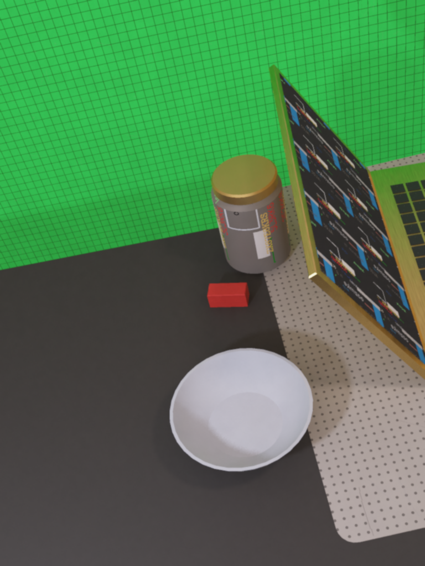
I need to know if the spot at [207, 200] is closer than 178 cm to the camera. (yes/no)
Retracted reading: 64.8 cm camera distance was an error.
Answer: yes
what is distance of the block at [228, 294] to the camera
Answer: 83.7 cm
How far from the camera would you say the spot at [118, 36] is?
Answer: 113.1 cm
